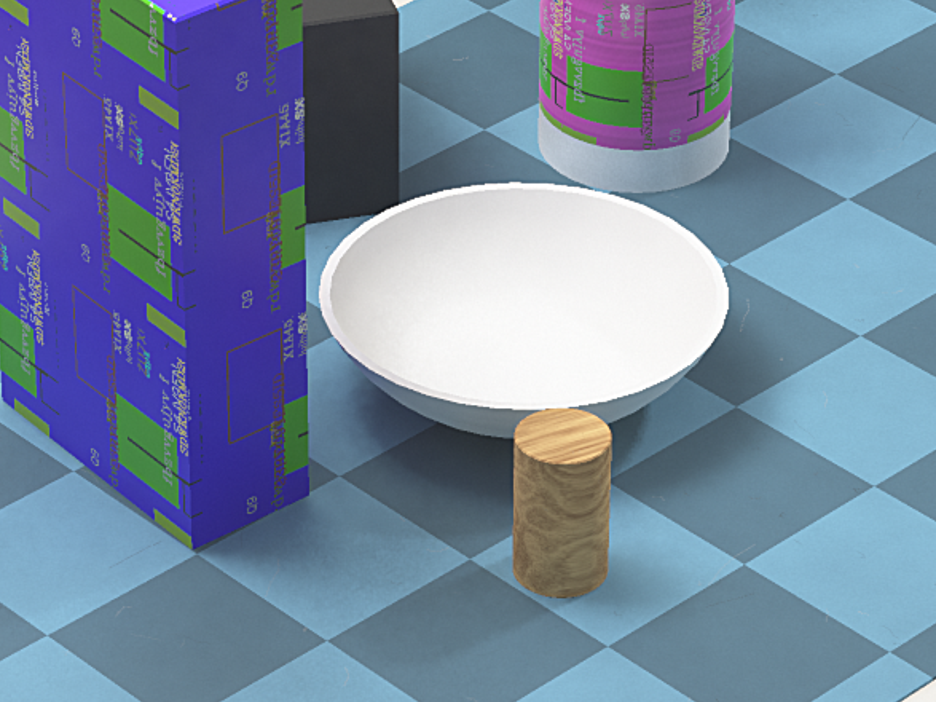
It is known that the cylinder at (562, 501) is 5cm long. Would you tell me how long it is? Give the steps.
Real size ≈ 5.0 cm (from the question)
Answer: 5.0 cm
